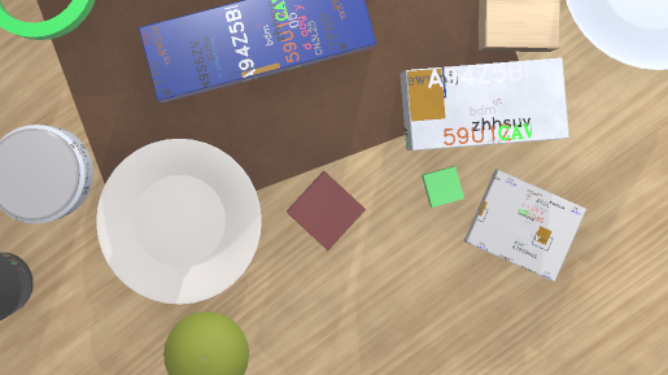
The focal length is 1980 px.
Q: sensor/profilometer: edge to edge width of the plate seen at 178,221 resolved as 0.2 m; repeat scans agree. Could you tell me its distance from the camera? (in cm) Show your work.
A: Physical size ~ 20.0 cm (from the question)
Endpoints: (96, 221), (261, 221)
Size in pixels = 261 - 96 = 165 px
Depth = focal length * physical size / size in pixels = 1980 * 20.0 / 165 = 240.0 cm
